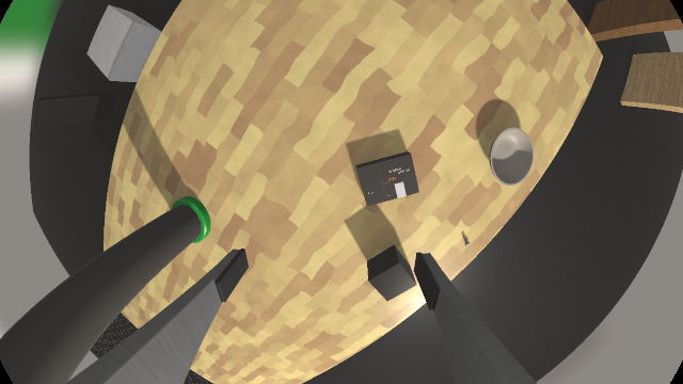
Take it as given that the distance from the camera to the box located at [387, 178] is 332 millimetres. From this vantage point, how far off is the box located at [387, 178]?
332 millimetres.
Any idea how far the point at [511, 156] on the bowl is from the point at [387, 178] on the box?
Approx. 226 millimetres.
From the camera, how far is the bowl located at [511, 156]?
Approx. 326 millimetres.
